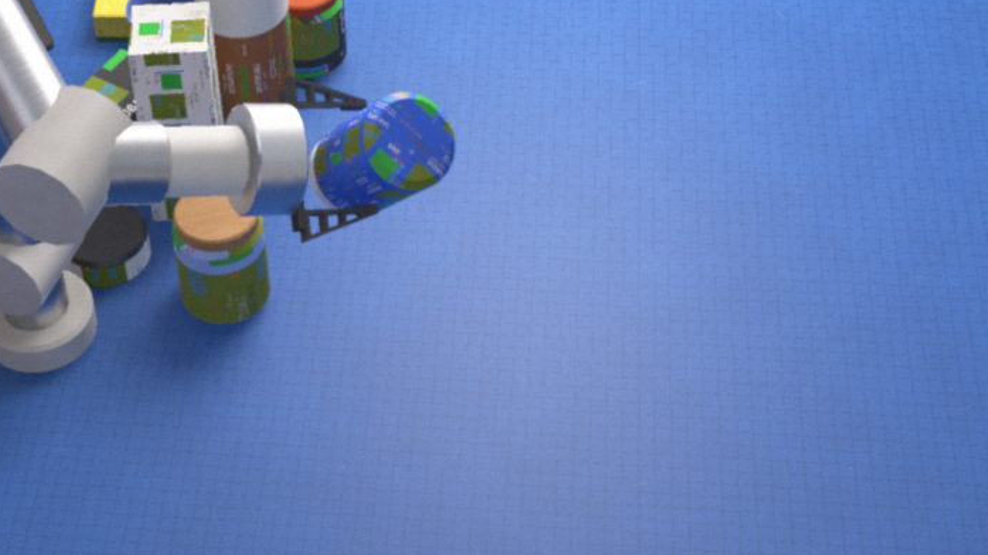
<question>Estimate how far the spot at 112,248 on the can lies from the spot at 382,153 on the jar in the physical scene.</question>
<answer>0.49 m.</answer>
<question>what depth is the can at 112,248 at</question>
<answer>1.99 m.</answer>
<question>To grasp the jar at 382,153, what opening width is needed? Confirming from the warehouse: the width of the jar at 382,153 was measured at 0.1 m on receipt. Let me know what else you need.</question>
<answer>0.1 m.</answer>
